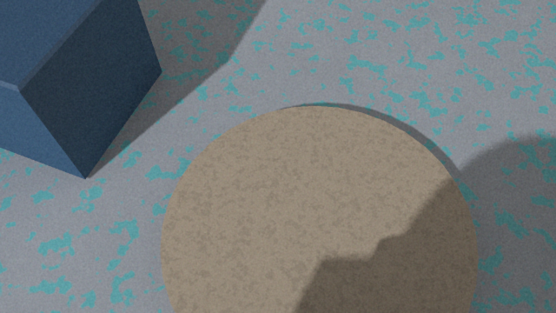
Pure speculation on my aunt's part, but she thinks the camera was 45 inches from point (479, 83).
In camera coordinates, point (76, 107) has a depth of 5 inches.
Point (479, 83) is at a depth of 6 inches.
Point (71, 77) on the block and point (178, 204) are 2 inches apart.
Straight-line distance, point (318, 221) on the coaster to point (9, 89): 3 inches.
